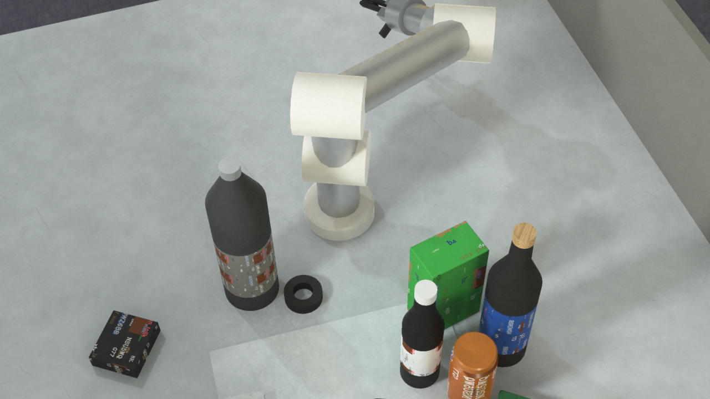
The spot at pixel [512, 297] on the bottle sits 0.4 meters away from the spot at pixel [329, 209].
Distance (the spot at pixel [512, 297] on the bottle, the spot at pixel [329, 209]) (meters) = 0.4
